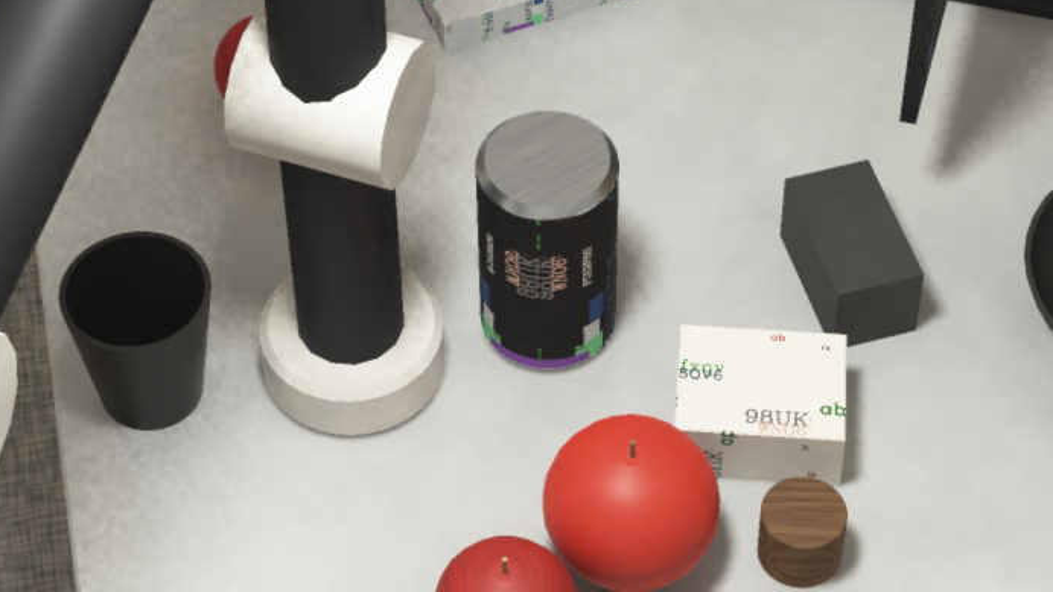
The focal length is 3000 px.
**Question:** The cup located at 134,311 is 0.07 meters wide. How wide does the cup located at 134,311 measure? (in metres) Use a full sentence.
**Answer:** The cup located at 134,311 measures 0.07 meters across.

